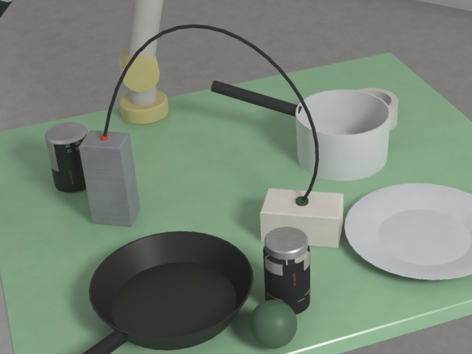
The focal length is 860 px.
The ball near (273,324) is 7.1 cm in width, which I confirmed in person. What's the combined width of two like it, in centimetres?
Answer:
14.2 cm.
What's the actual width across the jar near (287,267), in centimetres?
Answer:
7.1 cm.
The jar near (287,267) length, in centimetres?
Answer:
12 cm.
